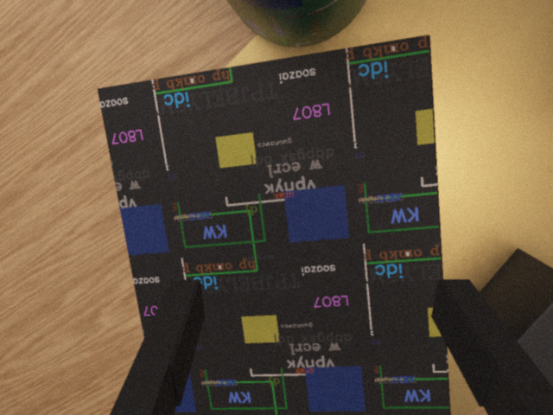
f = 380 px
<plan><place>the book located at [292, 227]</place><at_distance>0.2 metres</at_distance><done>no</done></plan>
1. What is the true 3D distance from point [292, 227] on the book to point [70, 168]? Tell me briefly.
Roughly 0.145 metres.
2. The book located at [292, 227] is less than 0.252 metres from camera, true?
Yes.
